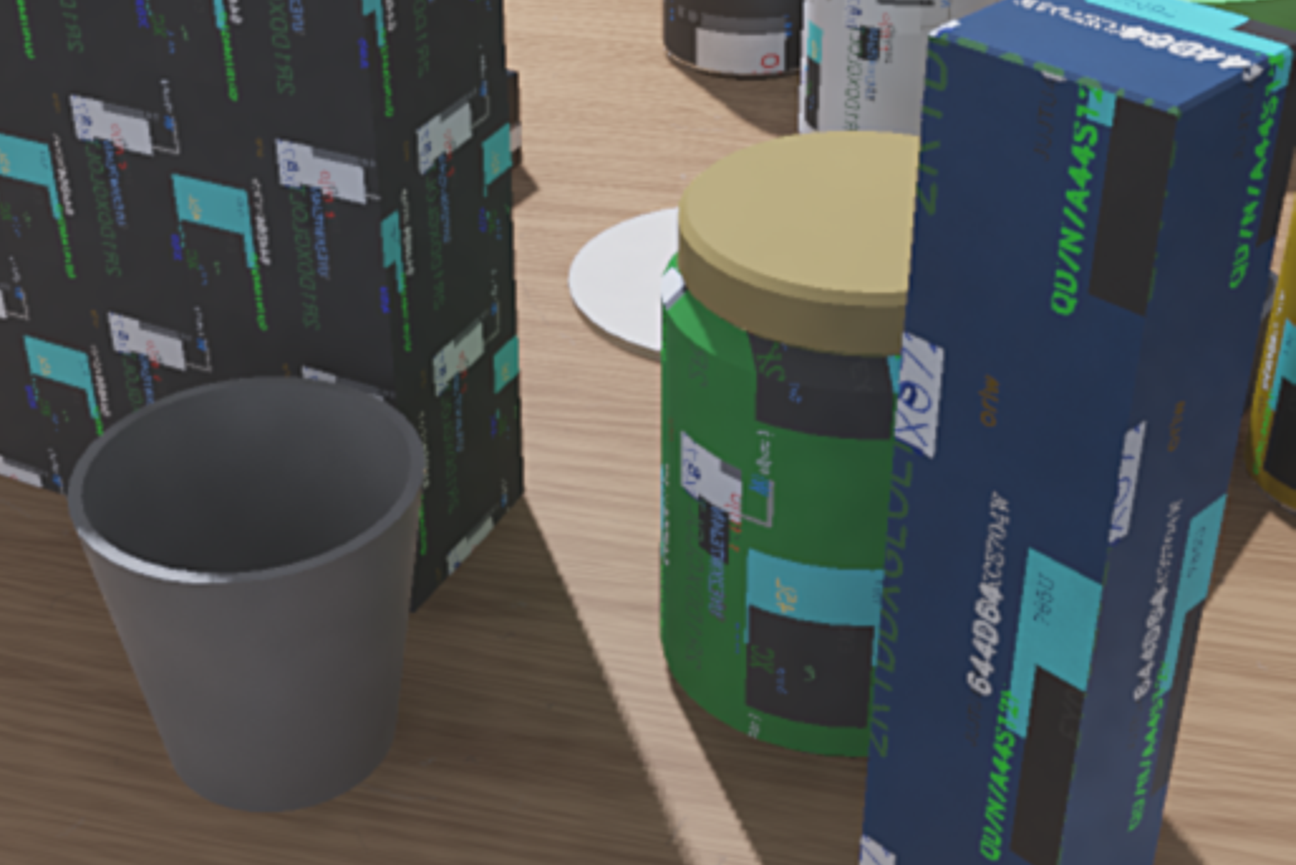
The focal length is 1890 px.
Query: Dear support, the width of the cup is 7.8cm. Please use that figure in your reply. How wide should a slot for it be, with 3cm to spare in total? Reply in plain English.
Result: That would be 10.8cm.
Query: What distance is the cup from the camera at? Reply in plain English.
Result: Along the camera's viewing axis, the cup is 45.3cm out.
